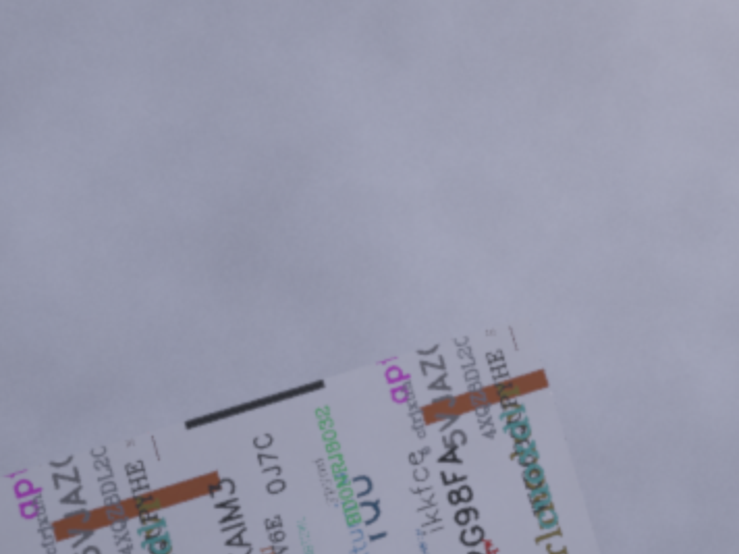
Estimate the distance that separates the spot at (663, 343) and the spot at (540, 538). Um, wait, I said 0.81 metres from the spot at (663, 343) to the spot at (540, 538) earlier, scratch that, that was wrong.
0.06 metres

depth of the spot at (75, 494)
0.22 metres

